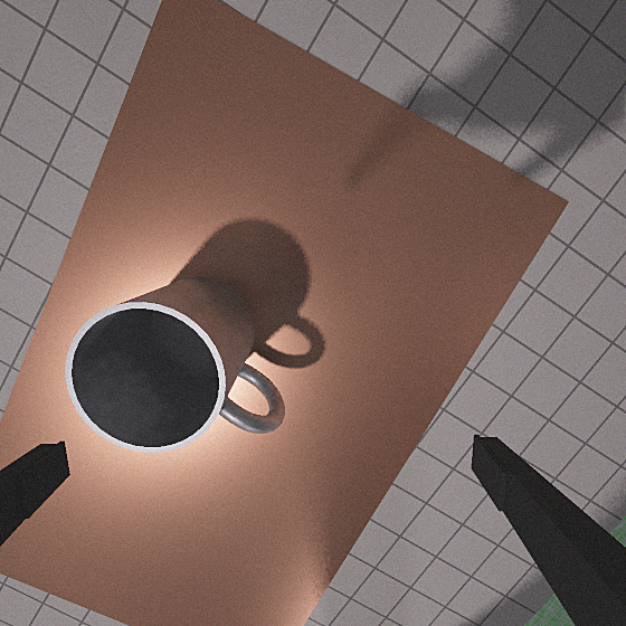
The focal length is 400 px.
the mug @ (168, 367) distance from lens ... 287 mm
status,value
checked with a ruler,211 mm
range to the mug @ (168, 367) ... 211 mm
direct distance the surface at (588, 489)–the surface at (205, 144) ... 284 mm
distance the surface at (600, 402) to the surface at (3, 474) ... 263 mm
